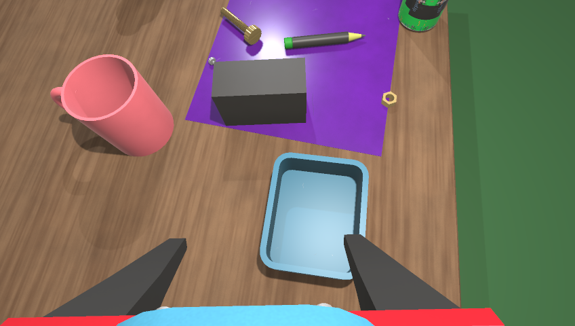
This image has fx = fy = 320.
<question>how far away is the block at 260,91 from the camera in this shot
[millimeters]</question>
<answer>Around 331 millimeters.</answer>
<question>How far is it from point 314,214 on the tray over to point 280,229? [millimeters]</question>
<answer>They're about 40 millimeters apart.</answer>
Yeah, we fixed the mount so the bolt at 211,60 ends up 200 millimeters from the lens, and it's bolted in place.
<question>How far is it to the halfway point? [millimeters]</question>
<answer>It works out to 100 millimeters.</answer>
